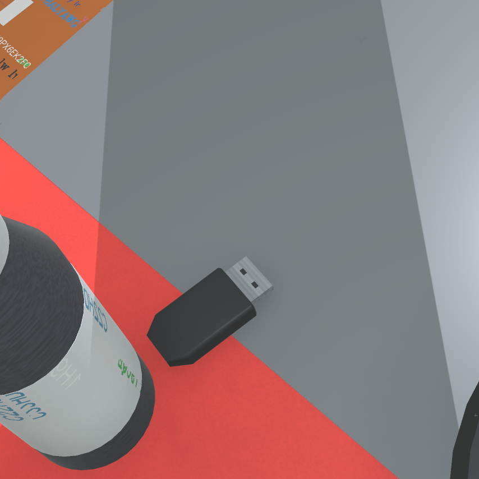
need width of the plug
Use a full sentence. The physical width of the plug comes out to 2 centimetres.
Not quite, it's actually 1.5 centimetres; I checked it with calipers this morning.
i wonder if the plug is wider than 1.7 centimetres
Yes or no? no
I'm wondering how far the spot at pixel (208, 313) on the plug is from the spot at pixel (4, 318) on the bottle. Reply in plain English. Straight-line distance, the spot at pixel (4, 318) on the bottle to the spot at pixel (208, 313) on the plug: 7.1 centimetres.
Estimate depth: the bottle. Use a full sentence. Relative to the camera, the bottle sits at a depth of 15.1 centimetres.
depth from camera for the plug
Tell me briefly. The depth of the plug is 21.2 centimetres.
